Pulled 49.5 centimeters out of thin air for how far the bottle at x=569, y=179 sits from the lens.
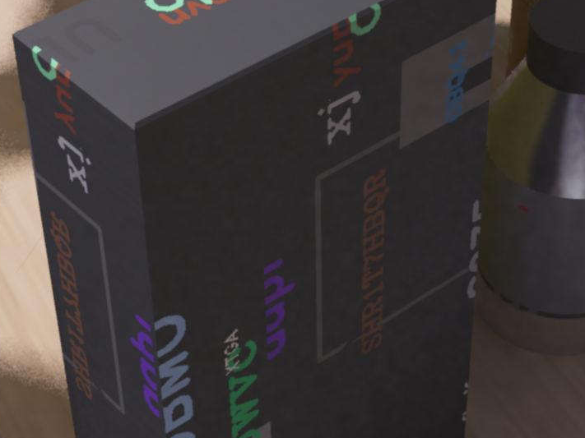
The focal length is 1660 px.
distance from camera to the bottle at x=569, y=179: 43.8 centimeters
